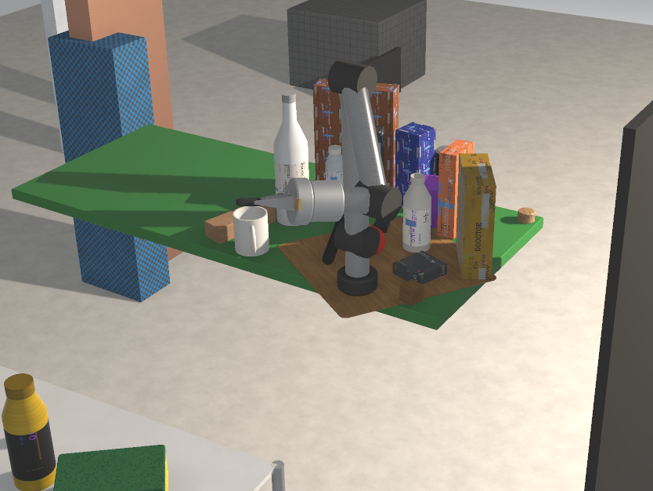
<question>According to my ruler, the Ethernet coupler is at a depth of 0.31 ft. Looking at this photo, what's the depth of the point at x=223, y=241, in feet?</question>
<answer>7.8 ft</answer>
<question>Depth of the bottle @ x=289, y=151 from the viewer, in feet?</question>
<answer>7.7 ft</answer>
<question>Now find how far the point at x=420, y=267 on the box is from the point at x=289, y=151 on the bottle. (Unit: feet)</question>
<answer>1.3 ft</answer>
